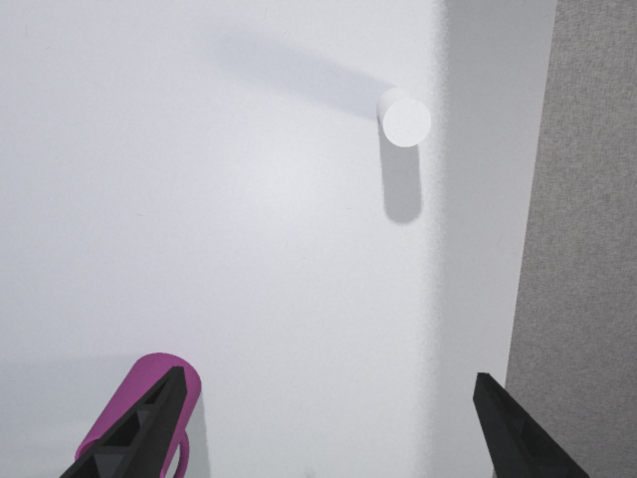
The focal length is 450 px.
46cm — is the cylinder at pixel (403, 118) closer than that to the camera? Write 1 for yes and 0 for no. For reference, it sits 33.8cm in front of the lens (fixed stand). 1
